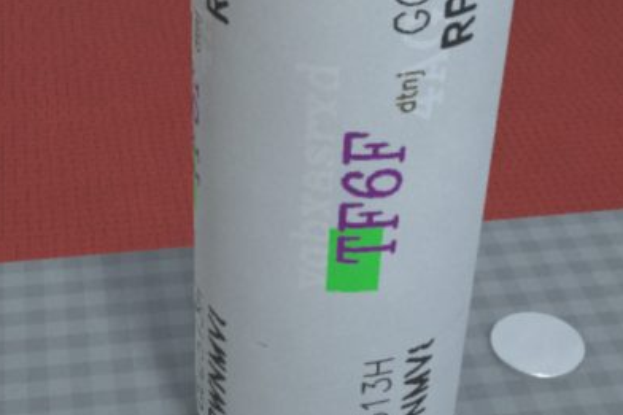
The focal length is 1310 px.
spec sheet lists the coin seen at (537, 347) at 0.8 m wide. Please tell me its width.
It looks closer to 0.8 inches, so I'd double-check that 0.8 m.
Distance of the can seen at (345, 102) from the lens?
approx. 7.9 inches
